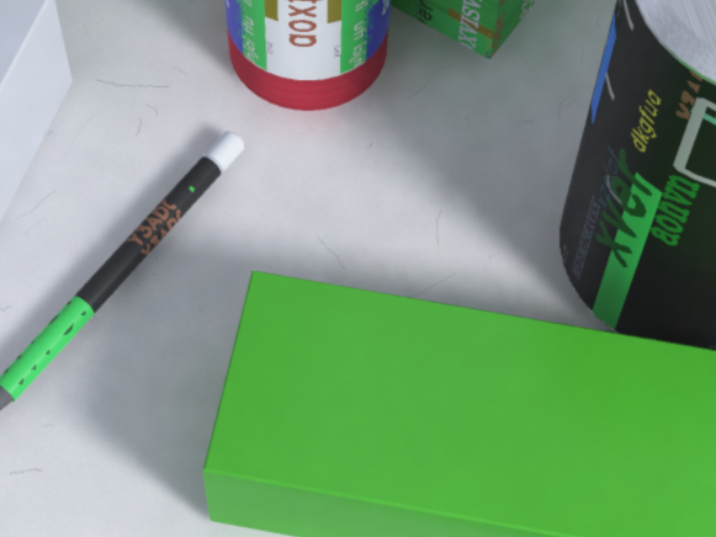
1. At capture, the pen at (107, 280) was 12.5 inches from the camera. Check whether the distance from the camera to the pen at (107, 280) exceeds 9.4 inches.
Yes
